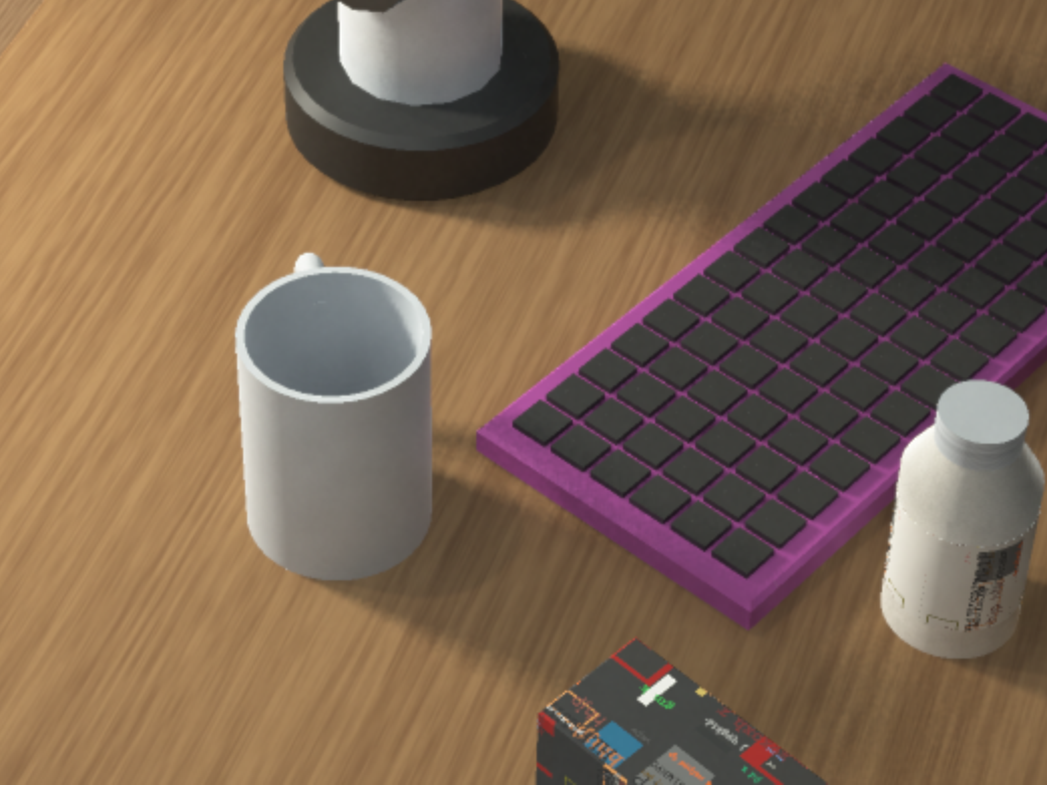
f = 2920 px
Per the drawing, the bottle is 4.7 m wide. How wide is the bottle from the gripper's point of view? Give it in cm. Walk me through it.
4.7 m can't be right, so I'll go by the picture.
Depth: about 99.5 cm
Edge pixels: (895, 507), (1036, 531)
Size in pixels = sqrt((1036 - 895)^2 + (531 - 507)^2) = 143 px
True size = depth * size in pixels / focal length = 99.5 * 143 / 2920 = 4.9 cm
